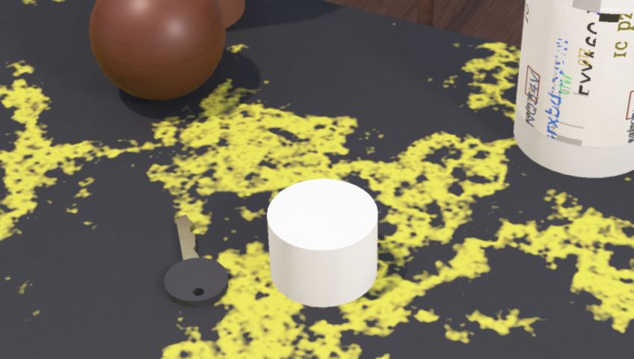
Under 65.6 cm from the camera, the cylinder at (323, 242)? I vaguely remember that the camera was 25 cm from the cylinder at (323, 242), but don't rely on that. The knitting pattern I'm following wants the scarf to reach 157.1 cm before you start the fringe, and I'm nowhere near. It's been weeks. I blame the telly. yes
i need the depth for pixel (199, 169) 50.1 cm
